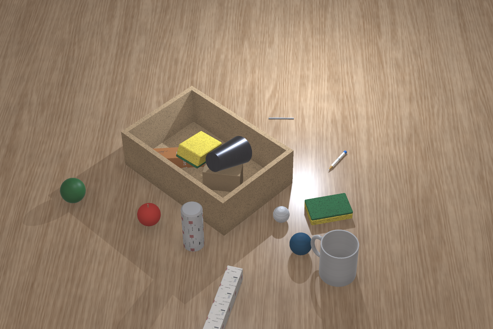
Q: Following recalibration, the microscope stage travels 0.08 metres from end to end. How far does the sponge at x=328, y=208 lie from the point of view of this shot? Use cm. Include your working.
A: Actual size: about 11.6 cm
Opposite edges: (306, 212), (350, 205)
Size in pixels = sqrt((350 - 306)^2 + (212 - 205)^2) = 45 px
Focal length: about 1010 px
Depth = focal length * actual size / size in pixels = 1010 * 11.6 / 45 = 260.4 cm
